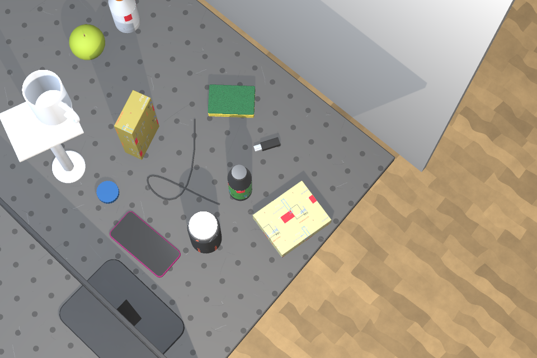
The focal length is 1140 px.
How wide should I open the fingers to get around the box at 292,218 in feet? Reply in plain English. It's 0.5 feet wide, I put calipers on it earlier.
0.5 feet wide.

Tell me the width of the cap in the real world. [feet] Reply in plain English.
0.2 feet

